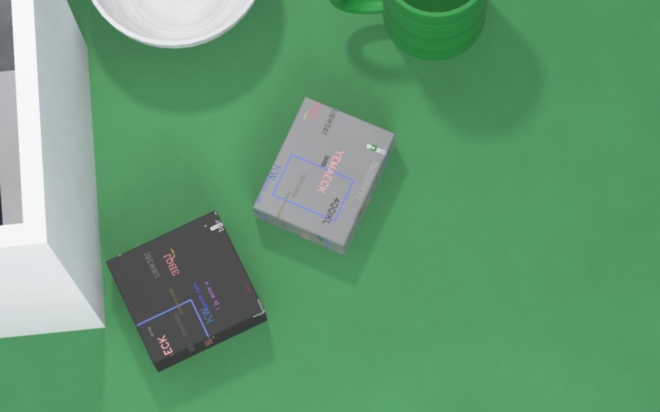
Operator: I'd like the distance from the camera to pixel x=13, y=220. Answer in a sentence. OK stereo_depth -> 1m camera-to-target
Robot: The depth is 1m.
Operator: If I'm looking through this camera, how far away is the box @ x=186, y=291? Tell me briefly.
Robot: 1m.
